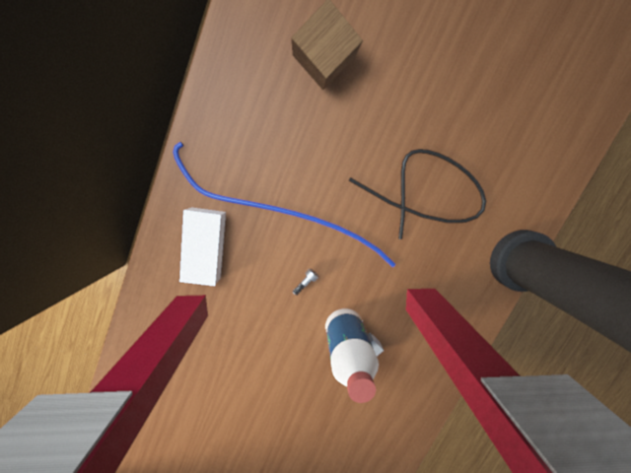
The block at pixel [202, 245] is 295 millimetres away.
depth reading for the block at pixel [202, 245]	295 millimetres
